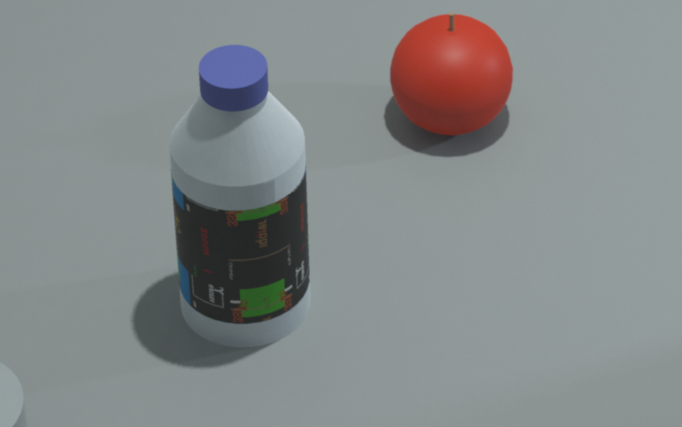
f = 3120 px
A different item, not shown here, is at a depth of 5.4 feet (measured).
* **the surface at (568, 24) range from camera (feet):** 5.3
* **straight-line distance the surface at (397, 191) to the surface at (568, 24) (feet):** 0.5
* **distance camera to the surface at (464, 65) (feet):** 4.9
